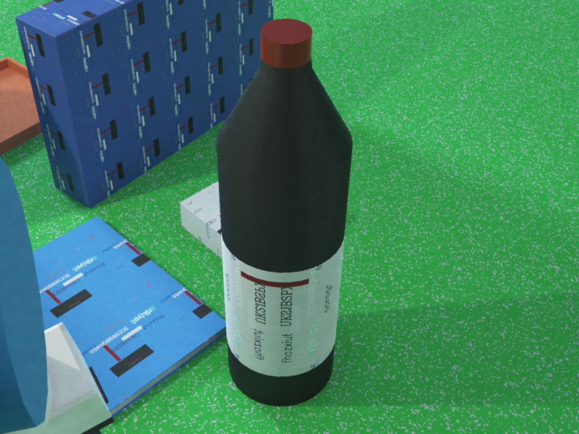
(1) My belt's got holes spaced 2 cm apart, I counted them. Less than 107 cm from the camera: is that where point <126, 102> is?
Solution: yes
